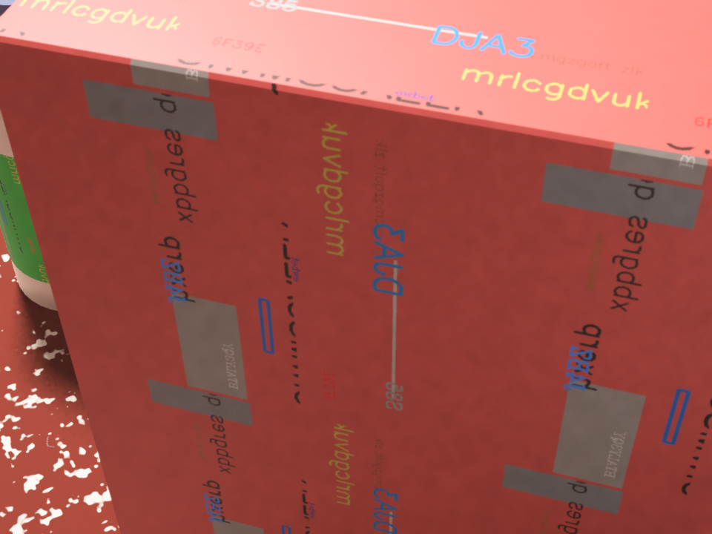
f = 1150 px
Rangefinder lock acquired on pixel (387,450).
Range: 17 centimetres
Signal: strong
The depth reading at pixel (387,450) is 17 centimetres.
